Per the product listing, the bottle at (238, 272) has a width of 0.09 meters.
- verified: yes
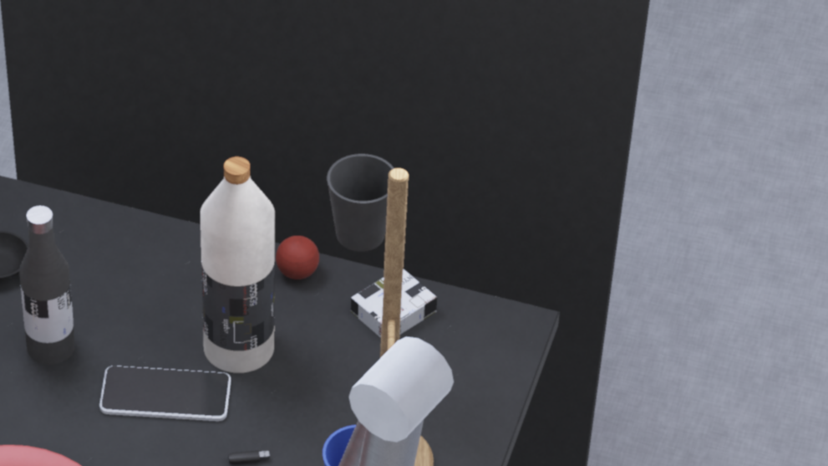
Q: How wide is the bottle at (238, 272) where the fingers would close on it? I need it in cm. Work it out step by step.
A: Physical size: about 9.0 cm (as stated)
Answer: 9.0 cm
